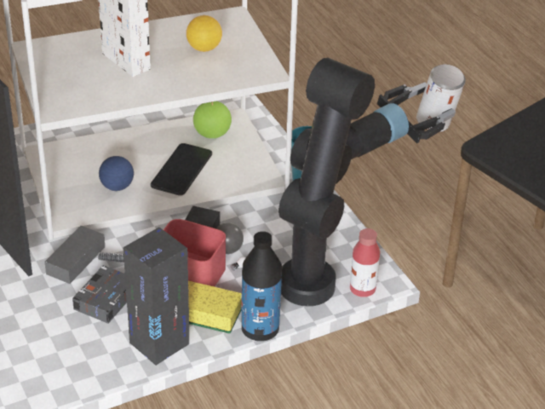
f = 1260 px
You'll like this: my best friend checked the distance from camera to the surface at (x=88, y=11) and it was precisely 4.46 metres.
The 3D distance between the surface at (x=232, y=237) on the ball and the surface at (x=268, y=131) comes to 0.39 metres.
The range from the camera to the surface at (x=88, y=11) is 4.46 metres.
